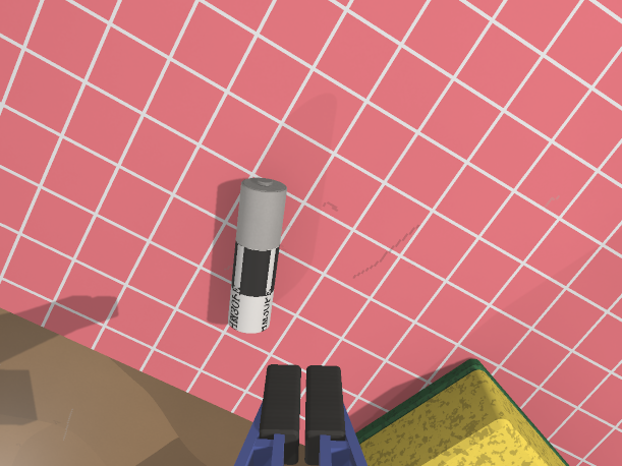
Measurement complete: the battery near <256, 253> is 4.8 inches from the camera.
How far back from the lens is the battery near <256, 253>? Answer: 4.8 inches from the camera.
